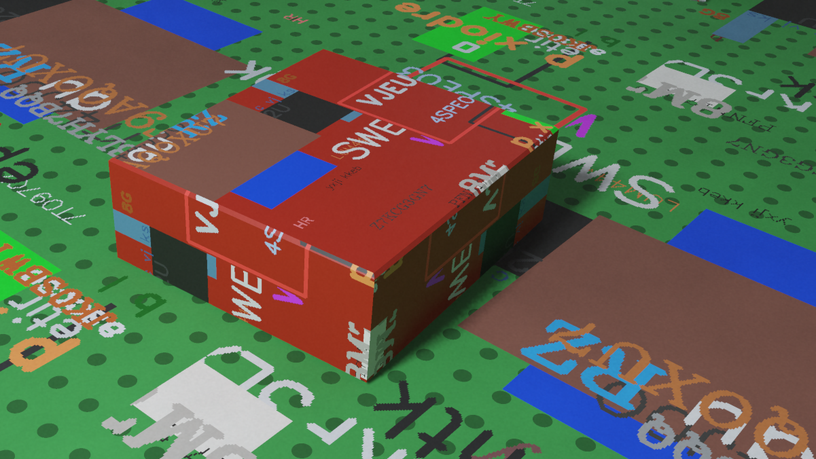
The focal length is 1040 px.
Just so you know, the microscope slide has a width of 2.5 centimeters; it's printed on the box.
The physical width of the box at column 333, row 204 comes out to 8 centimeters.
